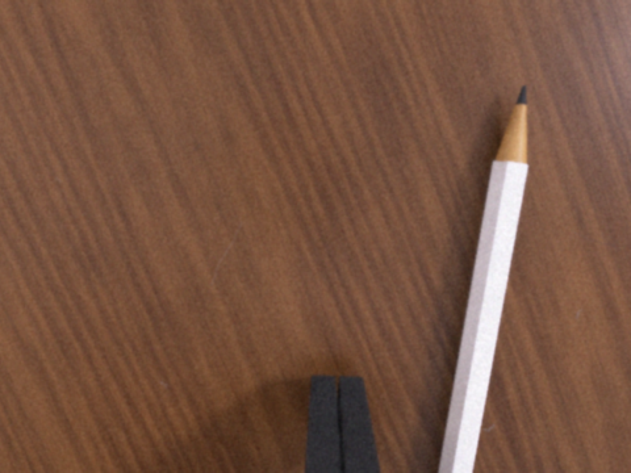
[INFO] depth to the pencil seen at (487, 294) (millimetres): 122
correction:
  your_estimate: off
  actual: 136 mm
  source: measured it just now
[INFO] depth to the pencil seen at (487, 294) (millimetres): 136
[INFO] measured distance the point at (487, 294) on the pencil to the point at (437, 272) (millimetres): 14
